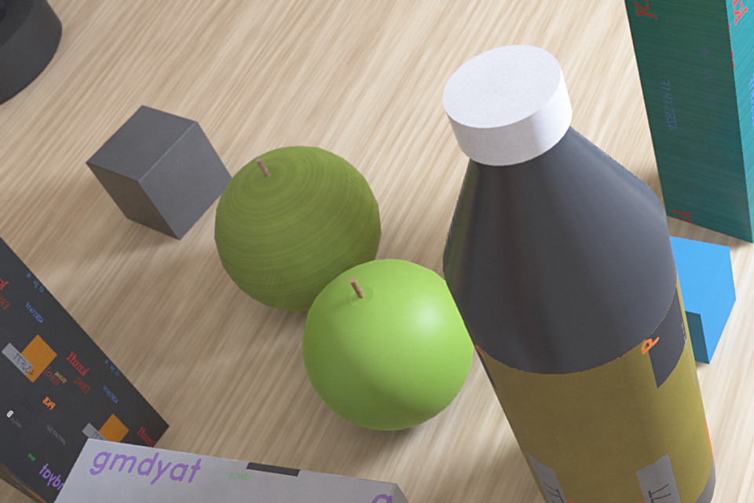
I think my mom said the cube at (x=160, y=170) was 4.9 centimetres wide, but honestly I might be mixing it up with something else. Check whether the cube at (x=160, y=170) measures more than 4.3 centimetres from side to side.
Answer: yes
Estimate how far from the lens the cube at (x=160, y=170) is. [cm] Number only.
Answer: 54.8
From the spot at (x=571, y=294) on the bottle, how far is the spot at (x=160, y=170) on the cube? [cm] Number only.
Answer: 32.5
